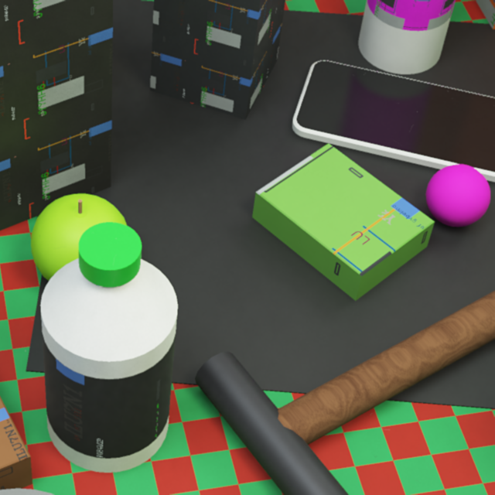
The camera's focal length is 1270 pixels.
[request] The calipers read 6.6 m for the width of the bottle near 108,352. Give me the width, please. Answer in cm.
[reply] It looks closer to 6.6 cm, so I'd double-check that 6.6 m.
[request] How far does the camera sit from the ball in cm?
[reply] 78.8 cm.
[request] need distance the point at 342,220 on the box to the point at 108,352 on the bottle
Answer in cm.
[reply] 23.2 cm.
